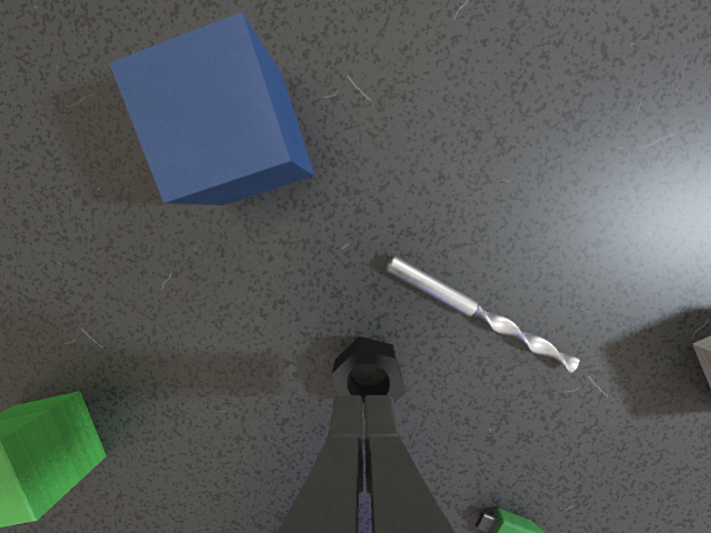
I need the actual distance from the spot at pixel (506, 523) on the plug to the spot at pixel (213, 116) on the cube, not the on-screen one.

191 millimetres

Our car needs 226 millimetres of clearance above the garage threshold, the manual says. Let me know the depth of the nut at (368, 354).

126 millimetres

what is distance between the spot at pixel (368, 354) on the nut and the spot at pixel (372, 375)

21 millimetres

